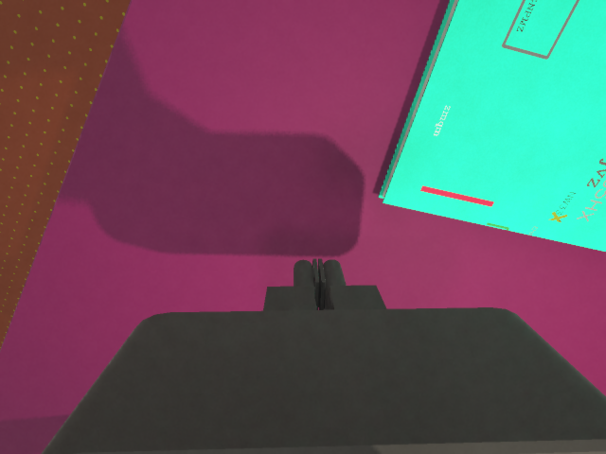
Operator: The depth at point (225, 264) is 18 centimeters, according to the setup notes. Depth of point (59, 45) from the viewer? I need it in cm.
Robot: around 62.5 centimeters
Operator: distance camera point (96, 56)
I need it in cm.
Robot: around 63.2 centimeters
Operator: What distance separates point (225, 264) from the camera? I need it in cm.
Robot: 18 centimeters
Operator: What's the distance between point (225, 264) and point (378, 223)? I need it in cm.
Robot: around 11 centimeters
